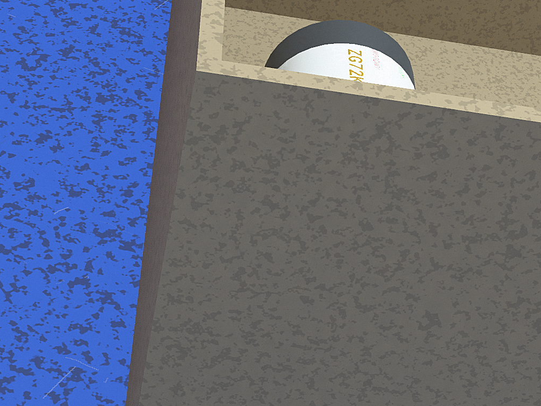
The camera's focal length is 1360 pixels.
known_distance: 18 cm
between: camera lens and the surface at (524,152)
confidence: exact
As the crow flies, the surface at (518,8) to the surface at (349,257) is 24.5 cm.
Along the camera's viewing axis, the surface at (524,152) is 18 cm out.
